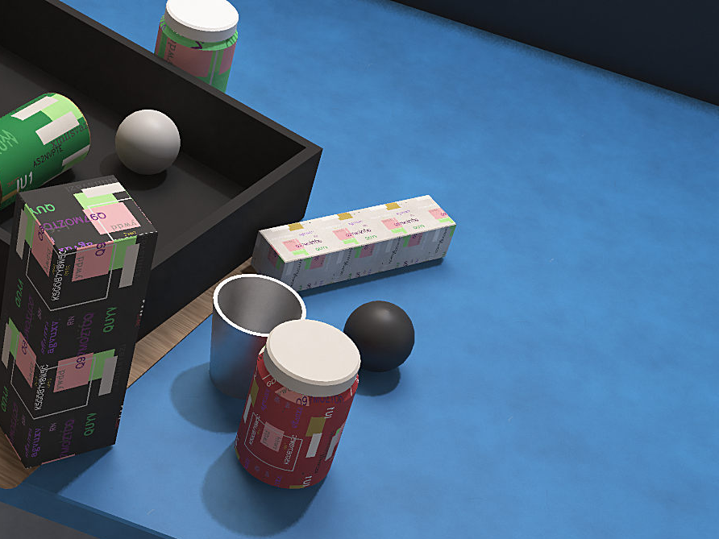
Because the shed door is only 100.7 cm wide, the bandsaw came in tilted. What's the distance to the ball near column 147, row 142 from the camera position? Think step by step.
True span ≈ 5.6 cm
Edge pixels: (115, 142), (180, 142)
Span in the image = 180 - 115 = 65 px
Focal length ≈ 1630 px
Distance from the camera = focal length · true span / span in the image = 1630 · 5.6 / 65 = 140.4 cm
